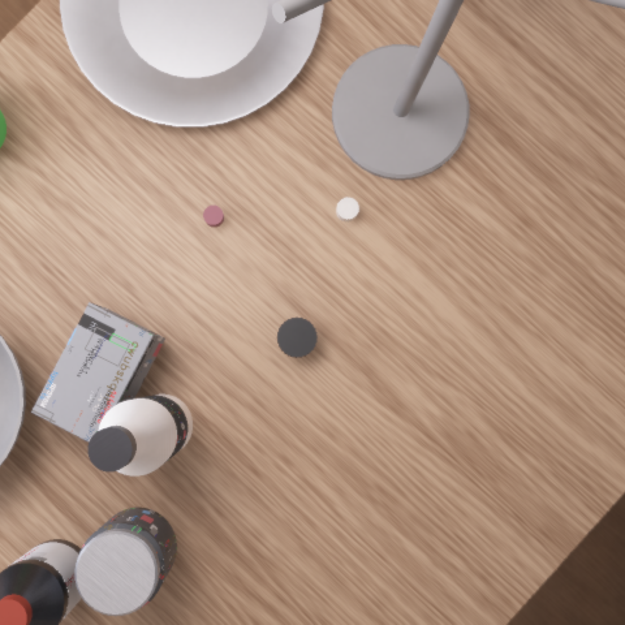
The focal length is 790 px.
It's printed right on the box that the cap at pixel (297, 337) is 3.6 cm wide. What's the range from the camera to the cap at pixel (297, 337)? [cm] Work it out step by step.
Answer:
Real size ≈ 3.6 cm (your figure)
Opposite edges: (277, 337), (317, 337)
Size in pixels = 317 - 277 = 40 px
Distance = focal length × real size / size in pixels = 790 × 3.6 / 40 = 71.1 cm
